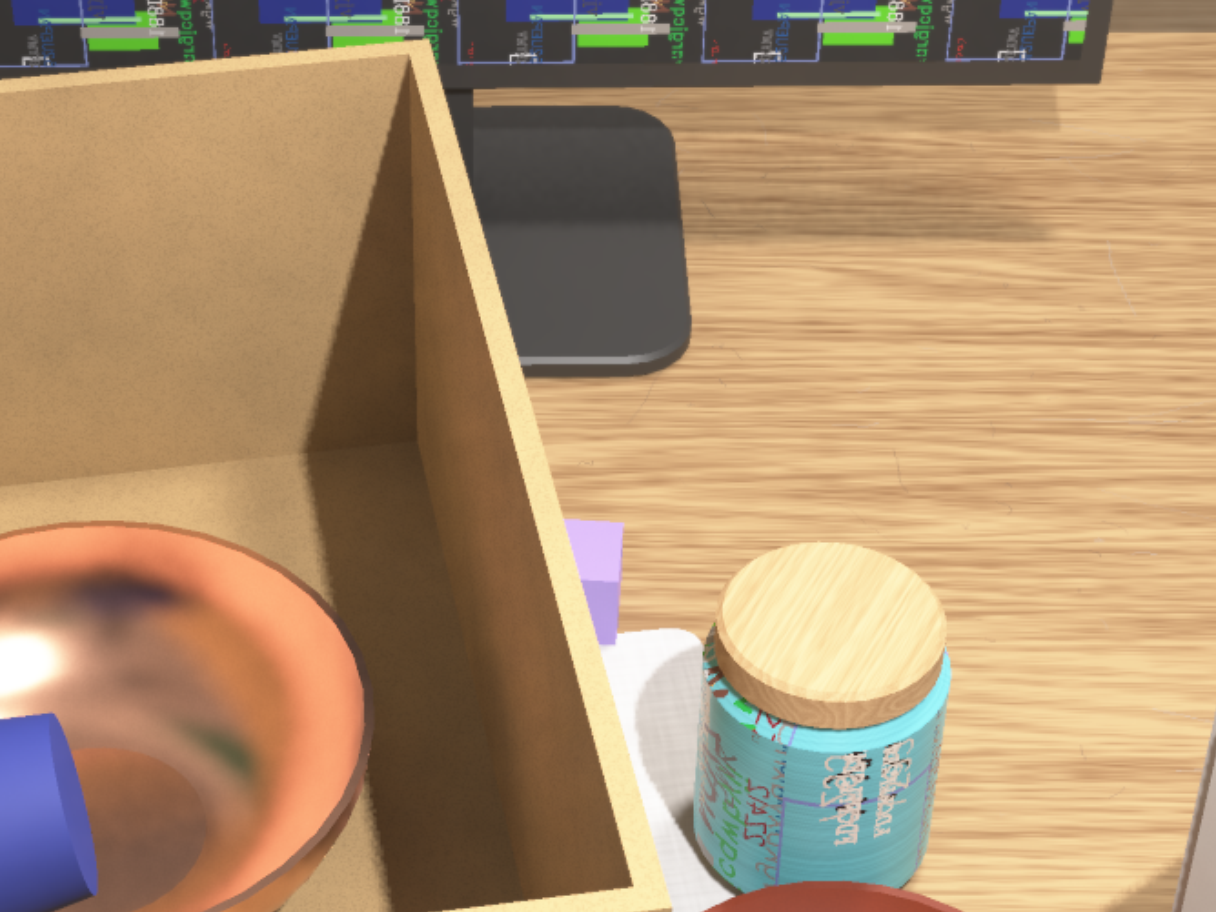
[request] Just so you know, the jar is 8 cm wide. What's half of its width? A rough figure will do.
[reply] 4 cm
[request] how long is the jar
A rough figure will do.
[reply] 11 cm
